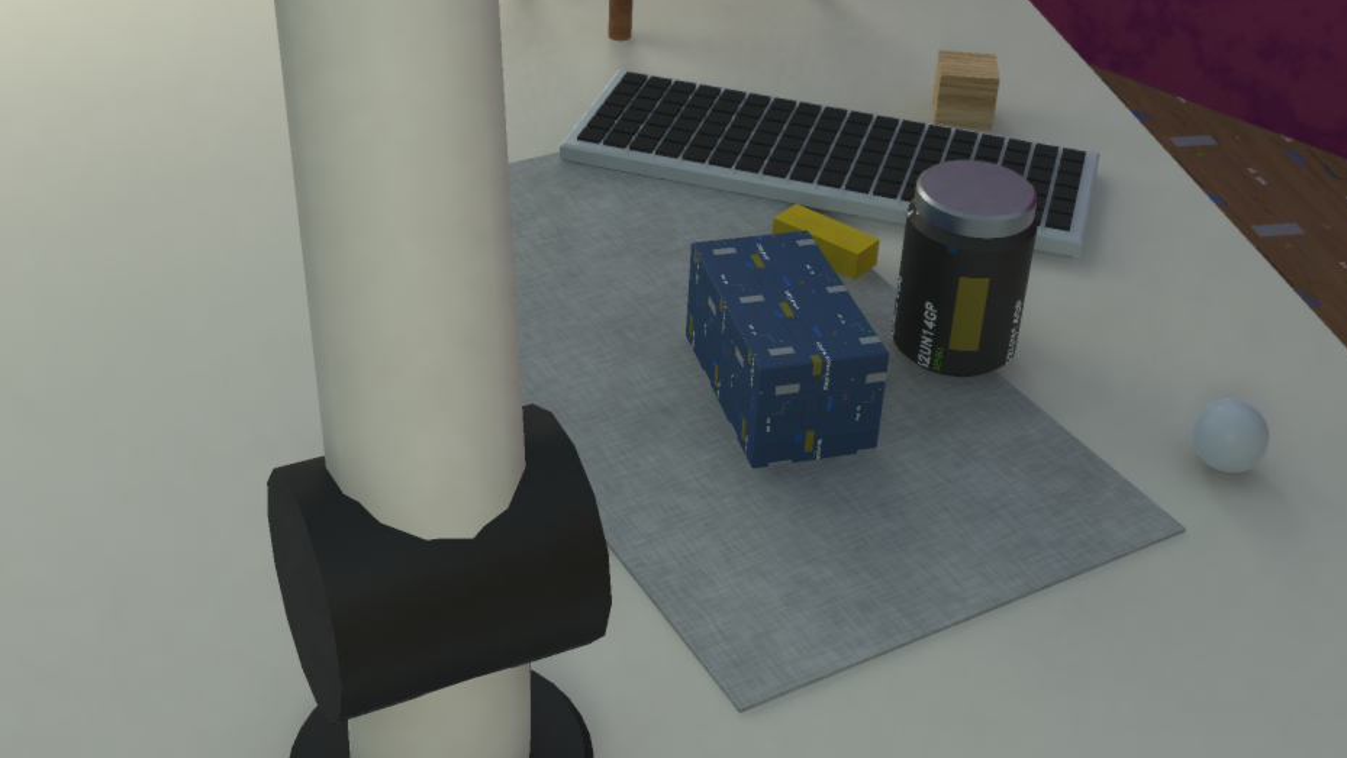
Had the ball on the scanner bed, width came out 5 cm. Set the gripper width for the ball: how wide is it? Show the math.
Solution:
Physical size = 5.0 cm (given)
There's nothing to calculate: the width is 5.0 cm.
